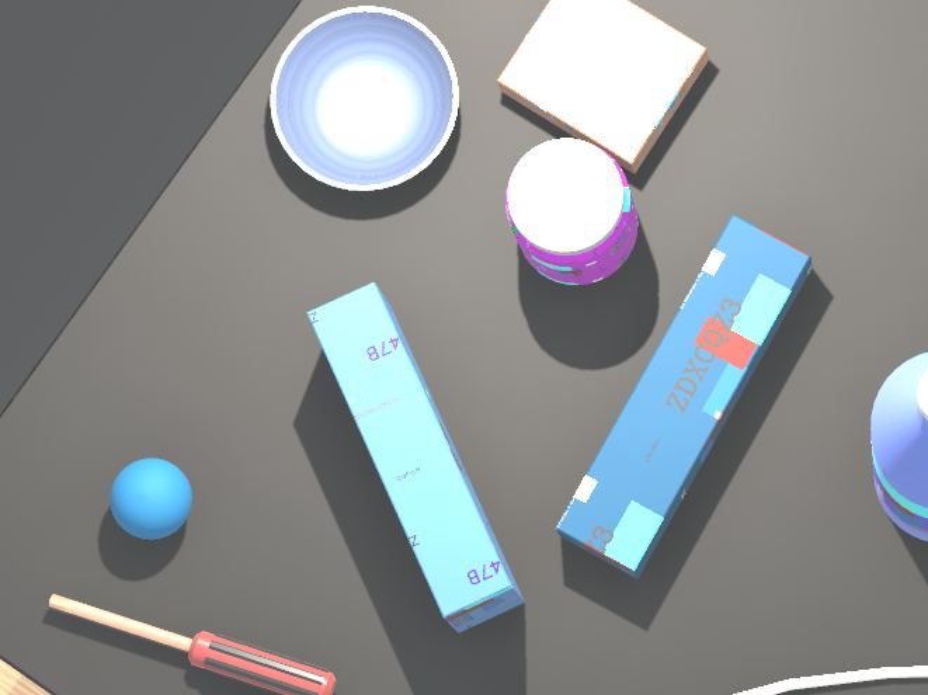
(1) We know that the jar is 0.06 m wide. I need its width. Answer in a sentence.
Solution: The span of the jar from edge to edge is 0.06 m.
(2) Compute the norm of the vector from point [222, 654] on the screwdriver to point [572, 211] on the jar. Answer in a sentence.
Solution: The segment joining point [222, 654] on the screwdriver and point [572, 211] on the jar has a length of 0.29 m.
